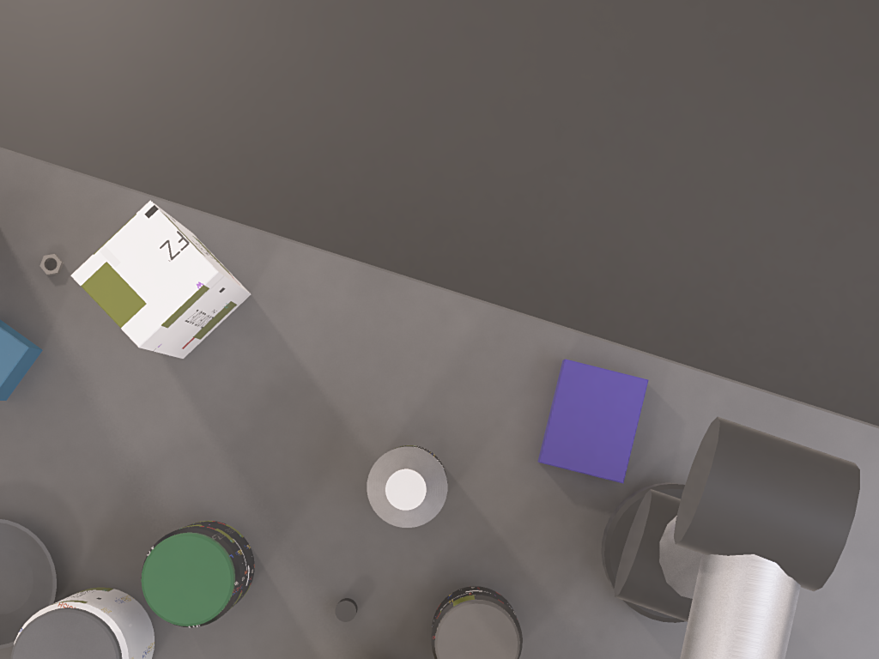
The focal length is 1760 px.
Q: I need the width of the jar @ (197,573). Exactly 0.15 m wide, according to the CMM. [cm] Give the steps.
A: True size = 15.0 cm, as given
There's nothing to calculate: the width is 15.0 cm.
